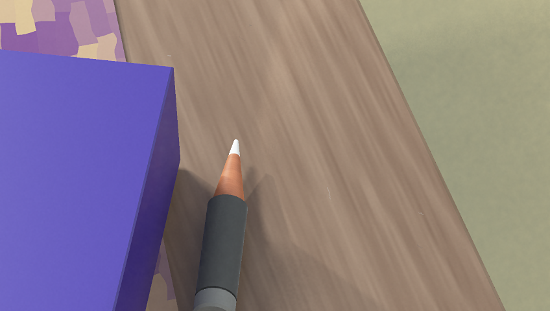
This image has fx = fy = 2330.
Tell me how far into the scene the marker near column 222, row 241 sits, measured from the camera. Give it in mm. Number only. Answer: 933
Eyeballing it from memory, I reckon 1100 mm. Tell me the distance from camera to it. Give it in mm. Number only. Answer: 933
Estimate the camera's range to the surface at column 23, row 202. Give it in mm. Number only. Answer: 890
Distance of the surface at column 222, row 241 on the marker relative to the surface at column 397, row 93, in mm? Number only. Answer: 119
